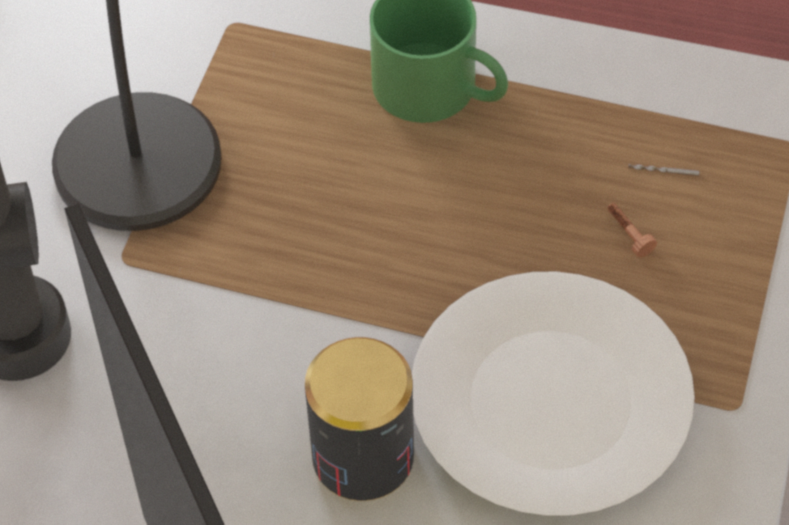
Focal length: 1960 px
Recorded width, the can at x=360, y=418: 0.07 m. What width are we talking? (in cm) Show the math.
Real span ≈ 7.0 cm (your figure)
Answer: 7.0 cm
